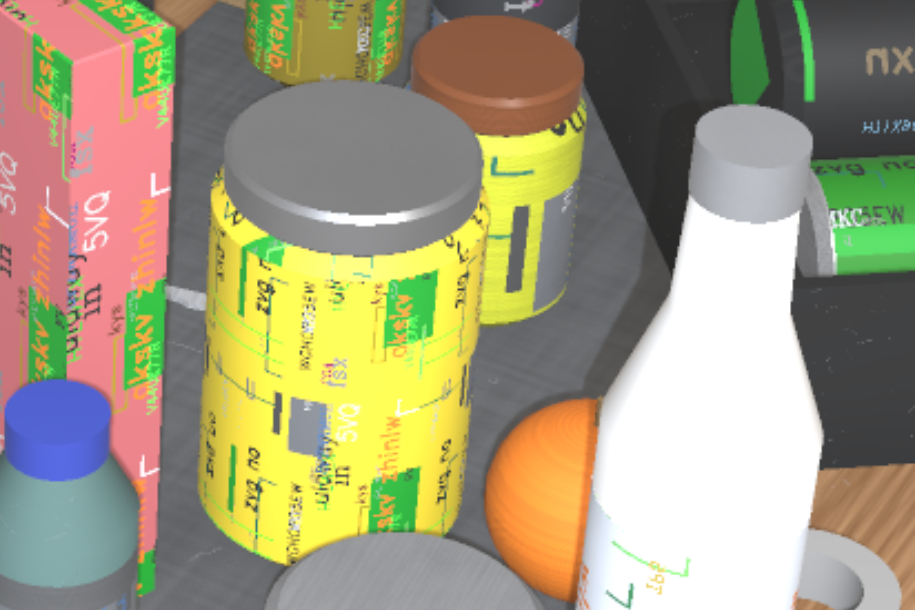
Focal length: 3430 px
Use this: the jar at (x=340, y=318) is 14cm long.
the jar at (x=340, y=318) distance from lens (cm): 100
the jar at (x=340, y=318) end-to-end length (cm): 14
